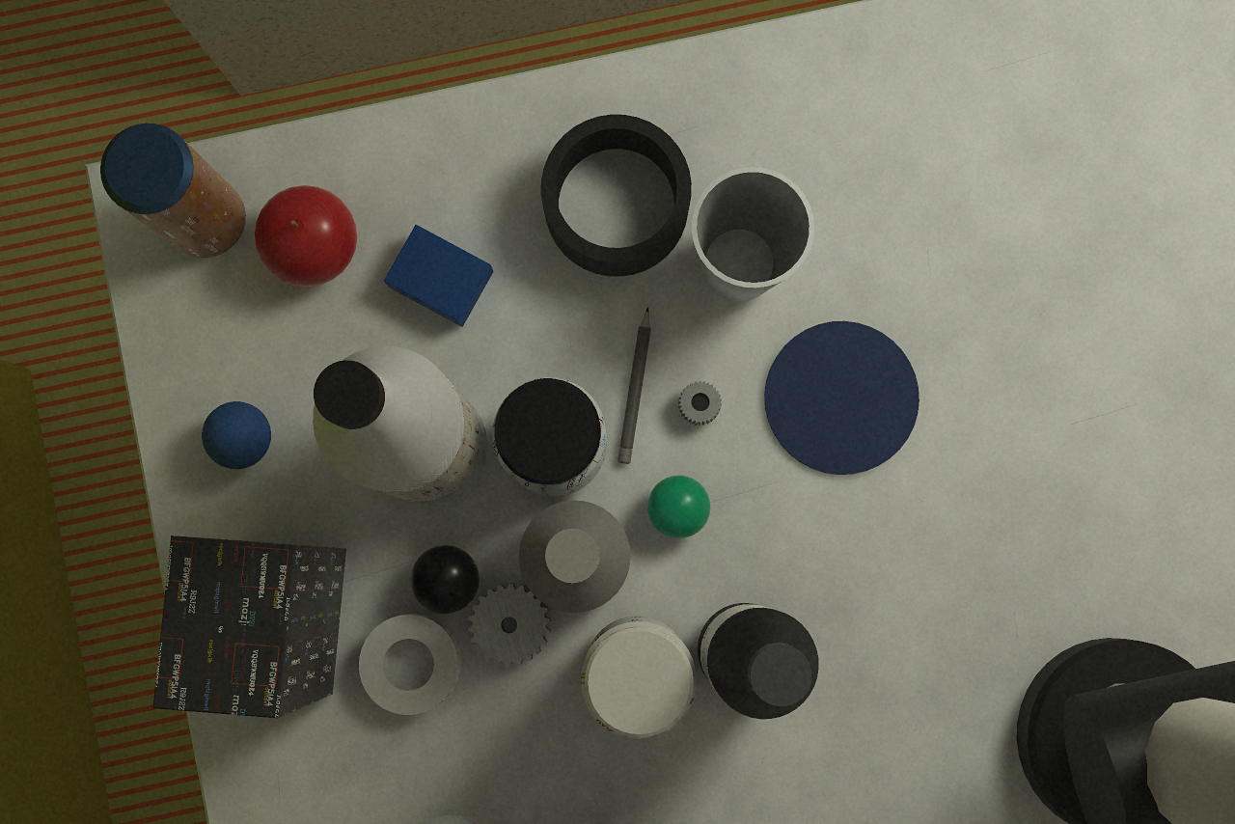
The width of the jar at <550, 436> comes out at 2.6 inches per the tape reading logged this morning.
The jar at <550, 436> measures 2.6 inches across.
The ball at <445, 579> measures 1.7 inches across.
